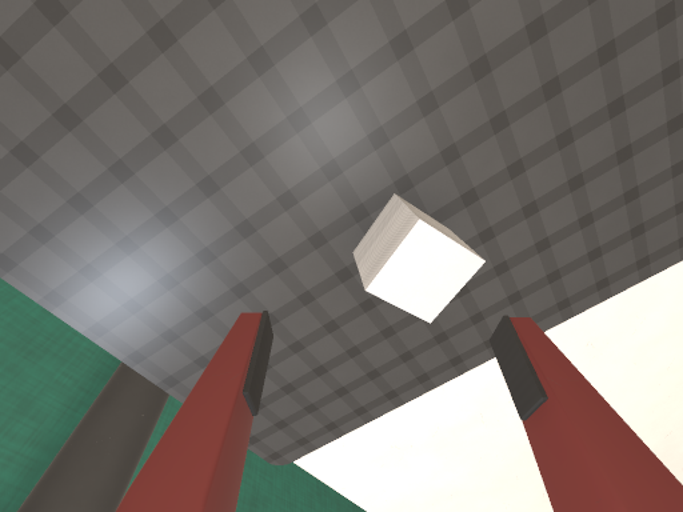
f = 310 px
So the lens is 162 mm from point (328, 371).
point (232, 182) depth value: 114 mm
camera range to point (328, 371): 162 mm
